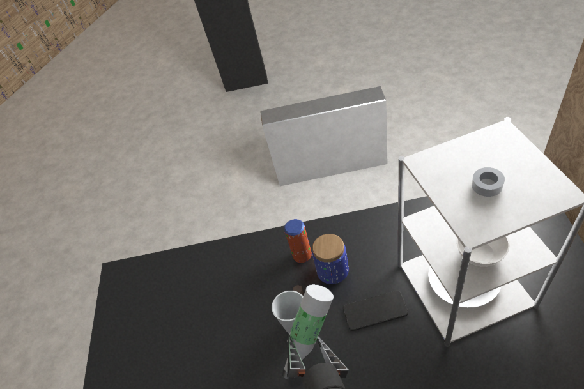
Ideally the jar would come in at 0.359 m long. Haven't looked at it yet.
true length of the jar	0.132 m
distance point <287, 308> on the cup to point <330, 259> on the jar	0.162 m
